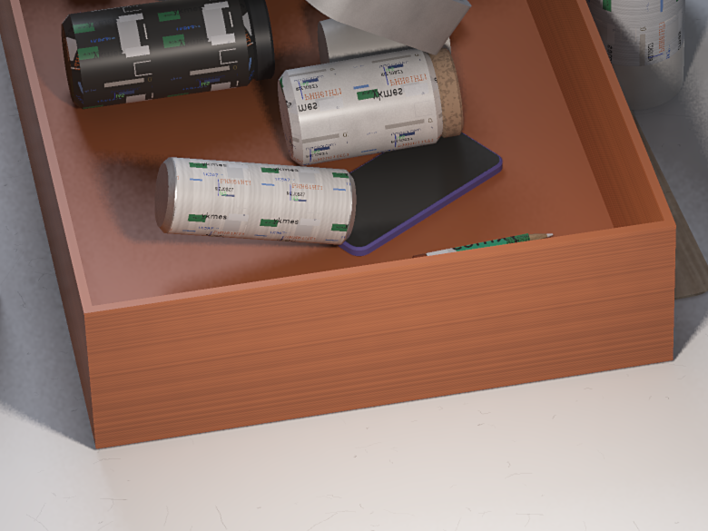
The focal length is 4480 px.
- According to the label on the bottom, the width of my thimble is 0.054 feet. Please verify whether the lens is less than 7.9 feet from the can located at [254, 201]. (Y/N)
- N
